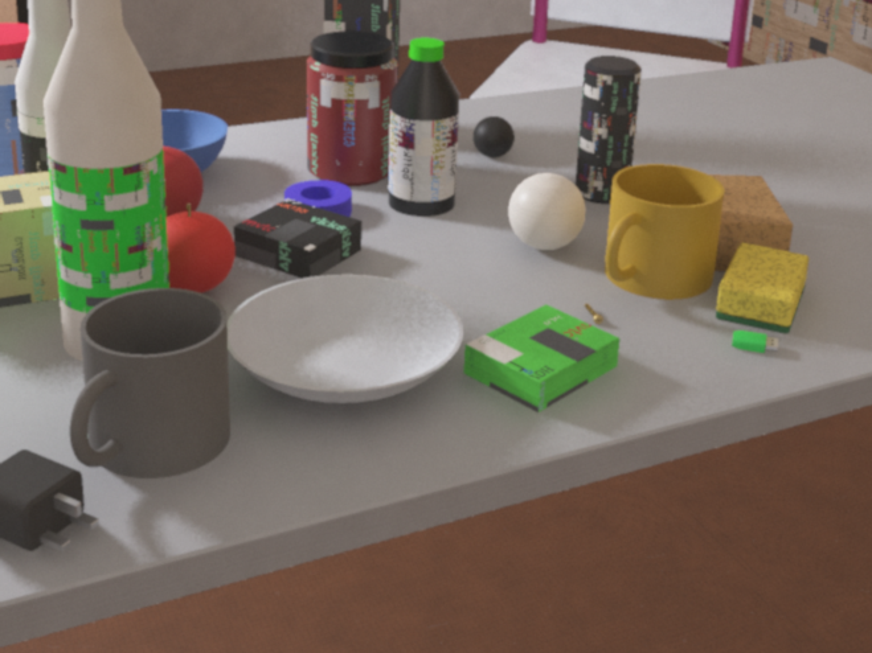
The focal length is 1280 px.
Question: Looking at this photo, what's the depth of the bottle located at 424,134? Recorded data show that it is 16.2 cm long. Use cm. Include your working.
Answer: True span = 16.2 cm (as stated)
Endpoints: (421, 216), (426, 39)
Span in the image = sqrt((426 - 421)**2 + (216 - 39)**2) = 177 px
Depth = focal length * true span / span in the image = 1280 * 16.2 / 177 = 117.2 cm
